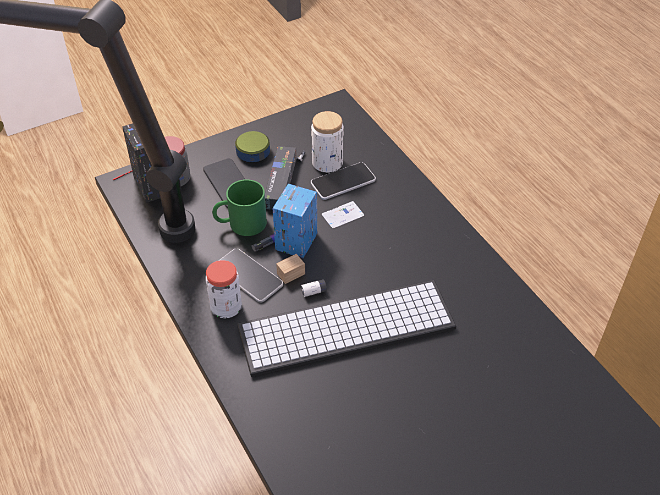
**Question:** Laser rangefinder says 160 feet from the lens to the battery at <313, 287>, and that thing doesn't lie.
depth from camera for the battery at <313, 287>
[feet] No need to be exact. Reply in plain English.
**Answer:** That 160 feet doesn't fit this picture. I'd estimate 6 feet.

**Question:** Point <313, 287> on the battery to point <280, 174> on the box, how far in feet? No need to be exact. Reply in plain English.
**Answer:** Roughly 1 foot in a straight line.

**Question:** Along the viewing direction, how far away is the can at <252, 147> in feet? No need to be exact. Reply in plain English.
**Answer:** The can at <252, 147> sits about 7 feet away.

